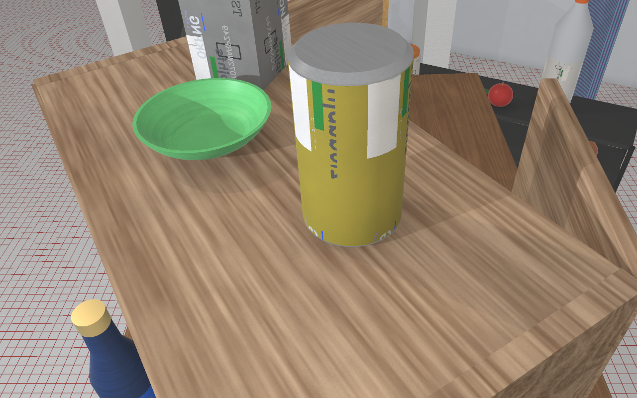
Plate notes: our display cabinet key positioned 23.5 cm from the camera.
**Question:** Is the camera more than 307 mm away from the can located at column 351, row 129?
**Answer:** no

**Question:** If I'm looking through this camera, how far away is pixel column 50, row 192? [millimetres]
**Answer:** approx. 2353 mm

